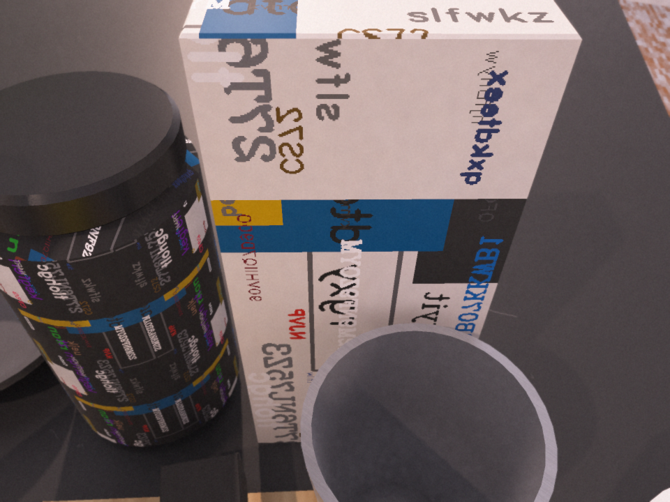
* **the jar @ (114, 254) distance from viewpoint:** 16.1cm
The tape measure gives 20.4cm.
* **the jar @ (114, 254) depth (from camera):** 20.4cm
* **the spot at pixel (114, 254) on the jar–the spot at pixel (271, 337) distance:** 7.5cm
